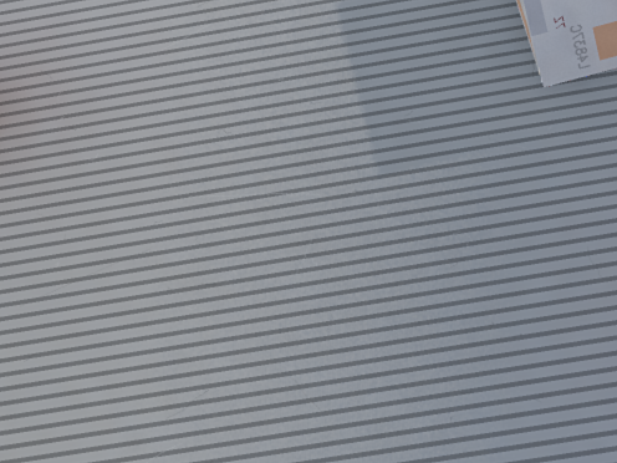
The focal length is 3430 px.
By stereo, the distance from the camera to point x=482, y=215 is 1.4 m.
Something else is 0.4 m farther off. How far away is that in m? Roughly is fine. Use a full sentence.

Going by the figure you gave, it's 1.8 m.

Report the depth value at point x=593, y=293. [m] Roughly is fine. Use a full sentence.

Point x=593, y=293 is at a depth of 1.3 m.

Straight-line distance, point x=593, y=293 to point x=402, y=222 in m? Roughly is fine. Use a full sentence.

The vector from point x=593, y=293 to point x=402, y=222 has a length of 0.1 m.

